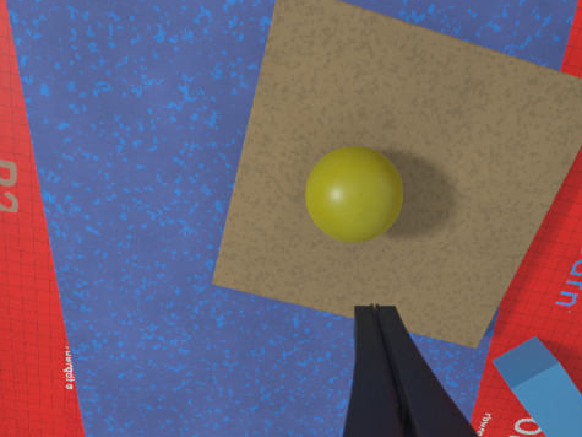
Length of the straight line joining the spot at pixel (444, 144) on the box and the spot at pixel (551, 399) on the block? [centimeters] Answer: My estimate is 17.4cm.
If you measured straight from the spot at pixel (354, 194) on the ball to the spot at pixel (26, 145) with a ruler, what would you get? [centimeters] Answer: Just about 18.2cm.
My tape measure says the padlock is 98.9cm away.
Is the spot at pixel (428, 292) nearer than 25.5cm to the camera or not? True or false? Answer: true
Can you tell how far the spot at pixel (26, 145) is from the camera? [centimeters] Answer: That's 21.6cm.
